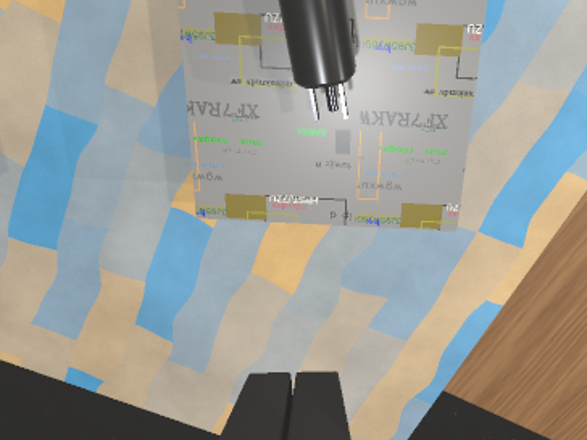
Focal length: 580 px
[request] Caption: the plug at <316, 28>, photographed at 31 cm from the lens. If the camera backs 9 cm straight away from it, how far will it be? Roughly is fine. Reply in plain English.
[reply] That comes to 40 cm.
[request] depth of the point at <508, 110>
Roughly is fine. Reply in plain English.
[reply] In camera coordinates, the point at <508, 110> has a depth of 41 cm.
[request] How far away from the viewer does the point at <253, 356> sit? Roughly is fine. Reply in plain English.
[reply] The point at <253, 356> is at a depth of 56 cm.
